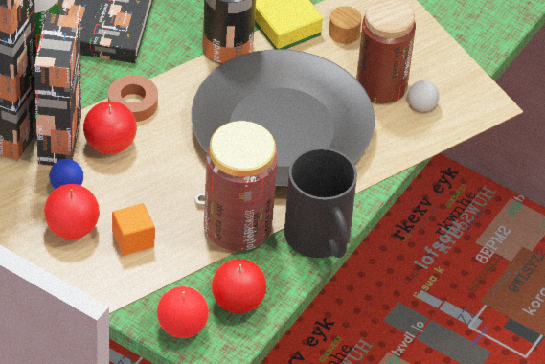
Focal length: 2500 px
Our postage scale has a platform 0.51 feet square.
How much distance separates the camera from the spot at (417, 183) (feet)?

Roughly 14 feet.

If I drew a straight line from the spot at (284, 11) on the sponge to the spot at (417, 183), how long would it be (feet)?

Somewhere around 3.5 feet.

